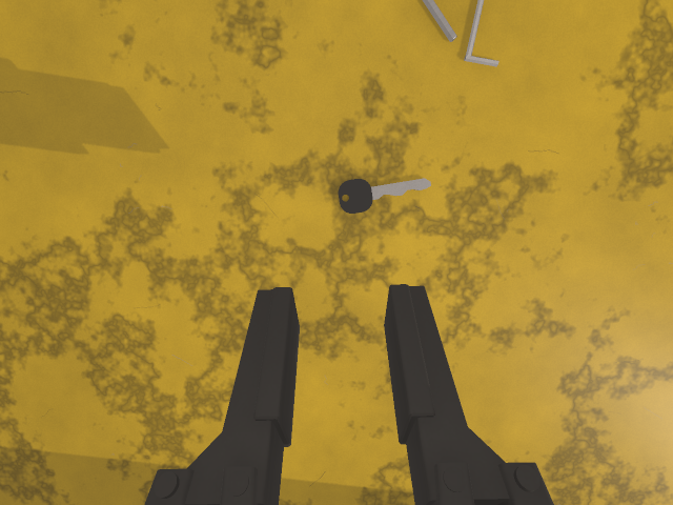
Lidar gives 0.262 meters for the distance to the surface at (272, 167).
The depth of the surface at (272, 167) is 0.262 meters.
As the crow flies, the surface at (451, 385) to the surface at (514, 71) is 0.242 meters.
